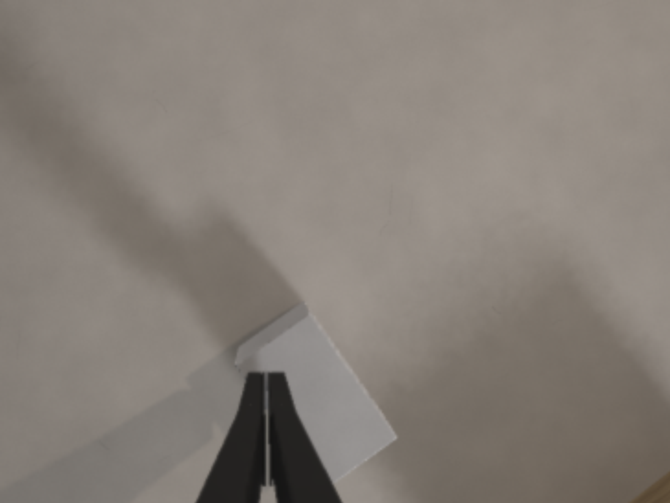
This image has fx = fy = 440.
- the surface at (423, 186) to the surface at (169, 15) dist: 13.3 centimetres
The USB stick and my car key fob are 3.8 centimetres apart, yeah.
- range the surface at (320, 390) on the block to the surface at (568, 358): 11.4 centimetres
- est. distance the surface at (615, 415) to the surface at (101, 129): 25.5 centimetres
